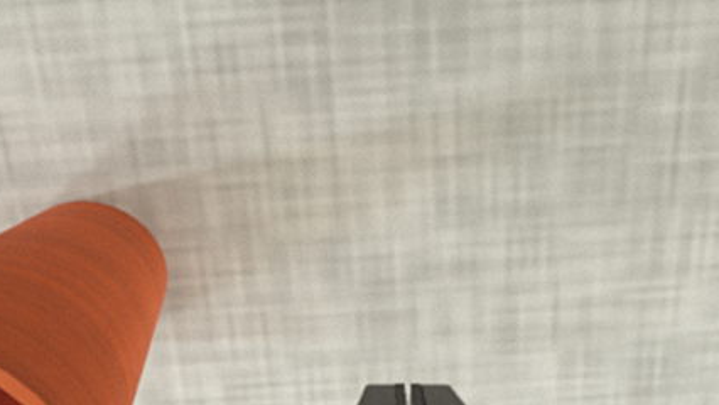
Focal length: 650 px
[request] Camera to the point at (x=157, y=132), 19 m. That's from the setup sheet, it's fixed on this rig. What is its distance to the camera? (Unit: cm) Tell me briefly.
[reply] It looks closer to 18.6 cm, so I'd double-check that 19 m.
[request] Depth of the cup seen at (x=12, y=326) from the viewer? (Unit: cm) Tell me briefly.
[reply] The depth is 11.9 cm.
